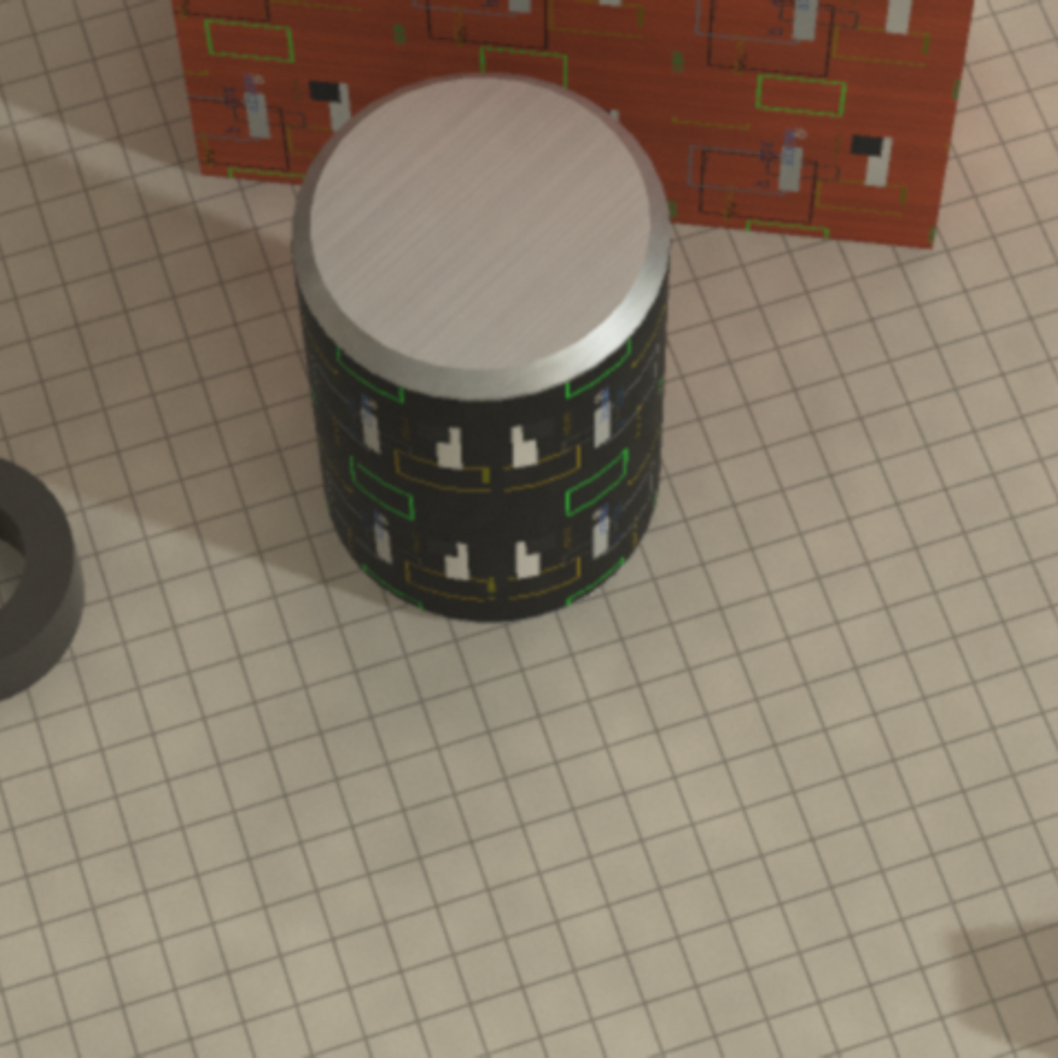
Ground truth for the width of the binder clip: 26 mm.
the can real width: 71 mm
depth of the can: 697 mm
